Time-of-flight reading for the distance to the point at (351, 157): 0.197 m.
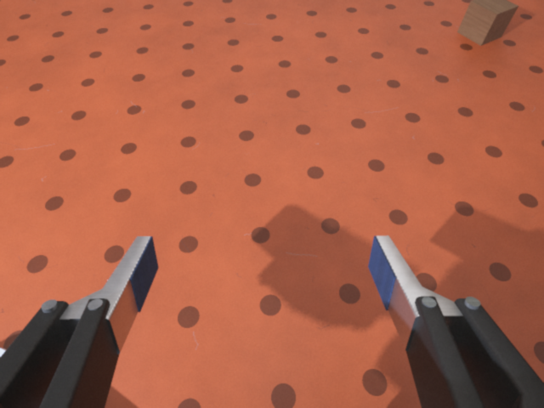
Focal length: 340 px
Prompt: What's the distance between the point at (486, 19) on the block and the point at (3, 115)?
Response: 0.344 m

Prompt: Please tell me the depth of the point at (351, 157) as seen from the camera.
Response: 0.197 m

